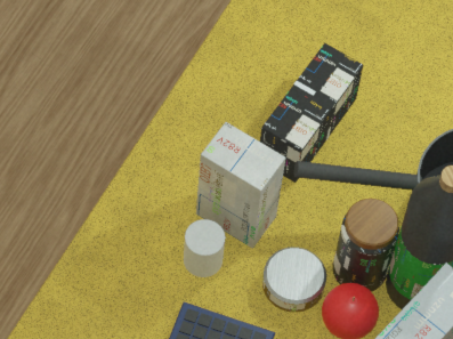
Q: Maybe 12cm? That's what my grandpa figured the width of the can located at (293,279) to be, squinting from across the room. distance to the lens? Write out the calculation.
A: True span ~ 8.4 cm
Edges: (263, 279), (325, 279)
Apparent span = 325 - 263 = 62 px
Focal length ~ 1930 px
Distance = focal length * true span / apparent span = 1930 * 8.4 / 62 = 261.5 cm
